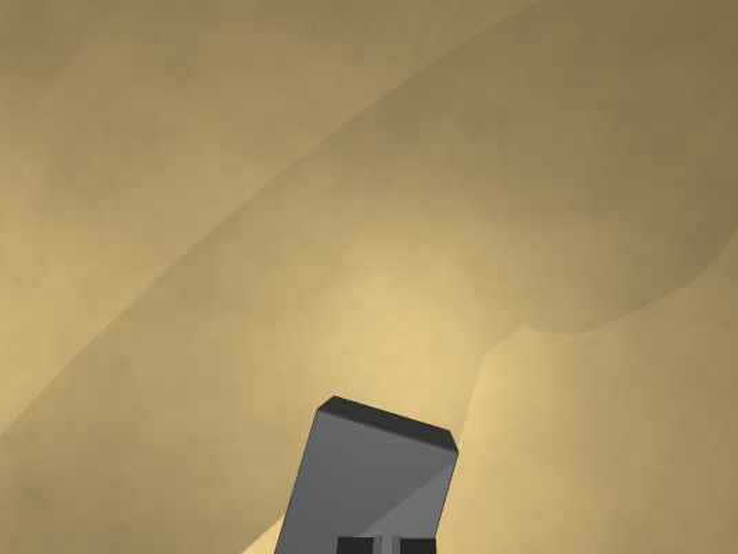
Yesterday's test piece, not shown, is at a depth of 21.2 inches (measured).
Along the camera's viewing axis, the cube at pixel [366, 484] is 8.4 inches out.
